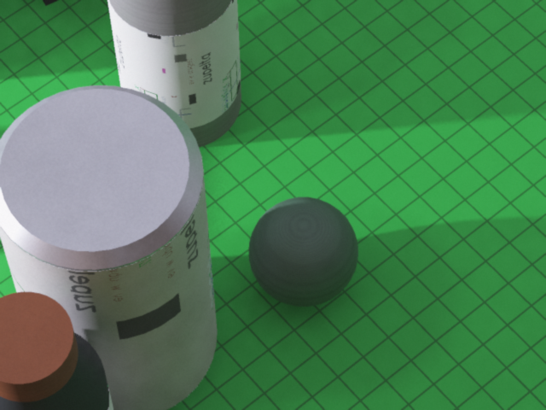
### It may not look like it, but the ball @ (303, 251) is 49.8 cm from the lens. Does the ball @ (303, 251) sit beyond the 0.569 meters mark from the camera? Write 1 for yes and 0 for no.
0

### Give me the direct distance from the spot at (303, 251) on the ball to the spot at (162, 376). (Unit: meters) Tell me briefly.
From the spot at (303, 251) on the ball to the spot at (162, 376) it is 0.054 meters.

